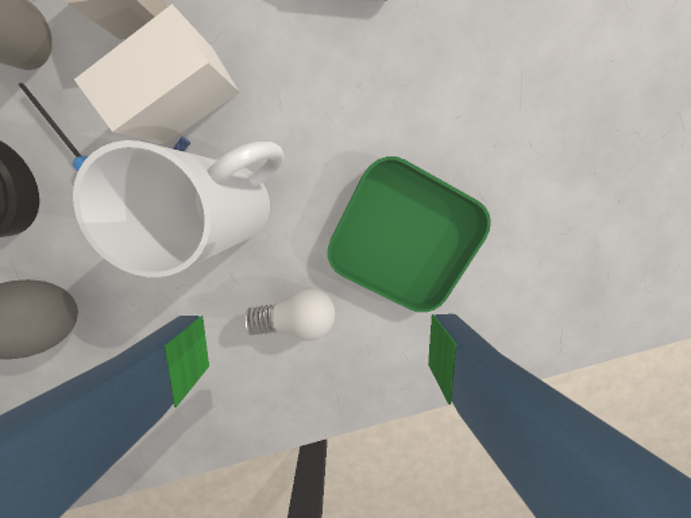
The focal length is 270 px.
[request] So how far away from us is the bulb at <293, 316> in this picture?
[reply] 22 centimetres
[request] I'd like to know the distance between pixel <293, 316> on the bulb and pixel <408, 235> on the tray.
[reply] 12.4 centimetres
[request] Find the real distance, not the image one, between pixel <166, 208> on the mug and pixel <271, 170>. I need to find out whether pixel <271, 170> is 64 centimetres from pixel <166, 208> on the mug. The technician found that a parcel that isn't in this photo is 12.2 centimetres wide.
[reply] 8.2 centimetres
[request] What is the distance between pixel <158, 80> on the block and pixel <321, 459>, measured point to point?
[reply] 150.4 centimetres
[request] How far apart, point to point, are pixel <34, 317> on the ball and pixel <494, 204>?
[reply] 39.7 centimetres
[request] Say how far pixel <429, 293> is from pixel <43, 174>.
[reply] 36.3 centimetres
